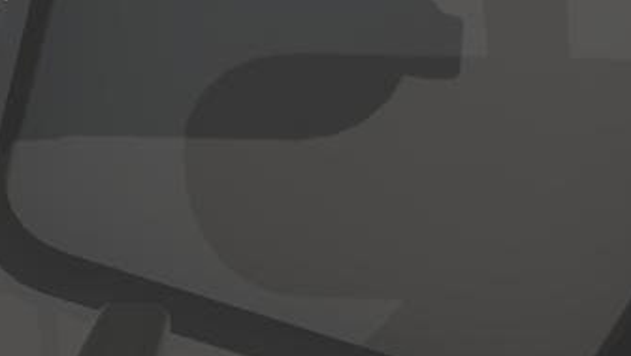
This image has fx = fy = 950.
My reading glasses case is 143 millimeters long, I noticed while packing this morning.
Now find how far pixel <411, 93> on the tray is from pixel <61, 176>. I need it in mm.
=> Somewhere around 89 millimeters.
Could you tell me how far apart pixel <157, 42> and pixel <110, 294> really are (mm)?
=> Approximately 66 millimeters.
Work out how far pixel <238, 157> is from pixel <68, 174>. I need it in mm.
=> Estimated: 42 millimeters.
